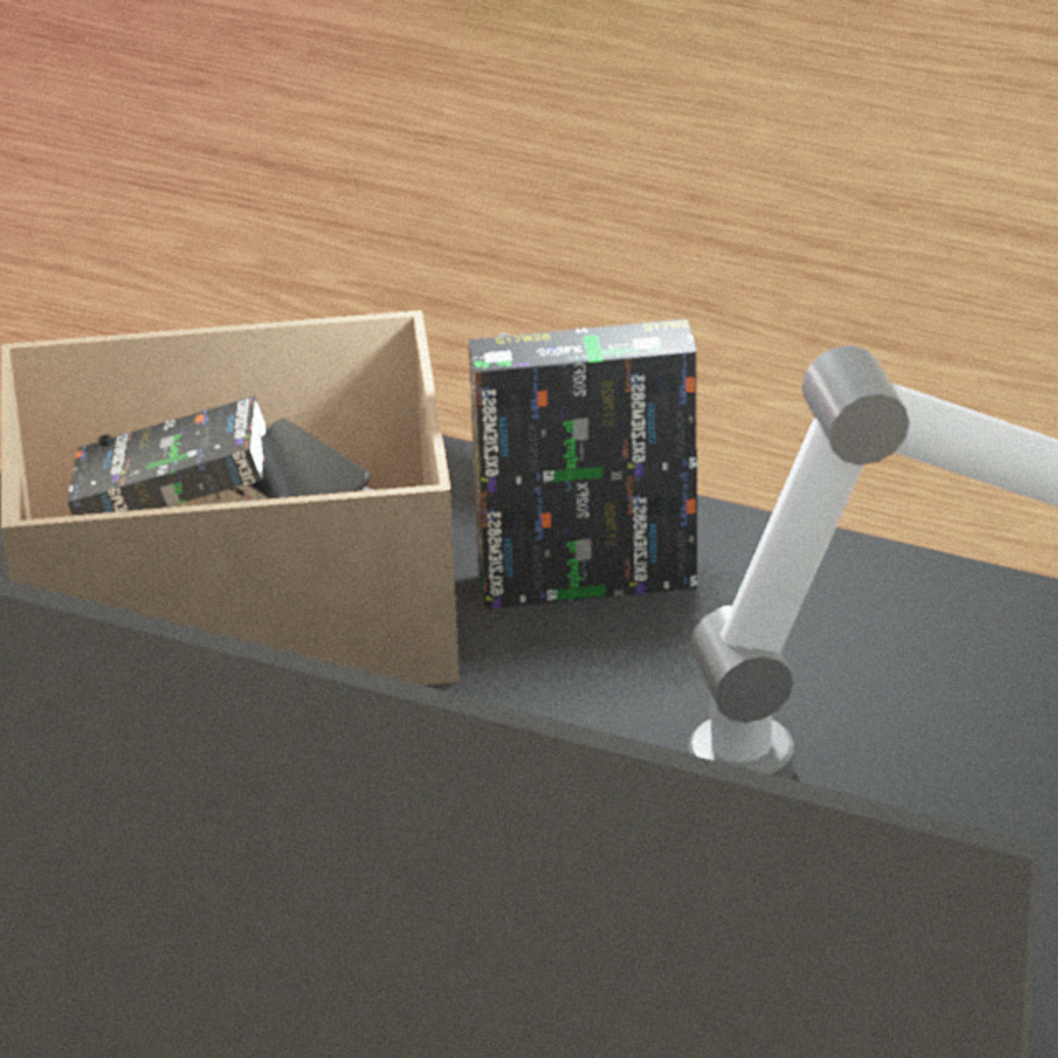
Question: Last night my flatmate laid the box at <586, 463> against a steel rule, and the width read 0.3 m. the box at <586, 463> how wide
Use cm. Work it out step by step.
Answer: Physical span ≈ 30.0 cm (from the question)
There's nothing to calculate: the width is 30.0 cm.
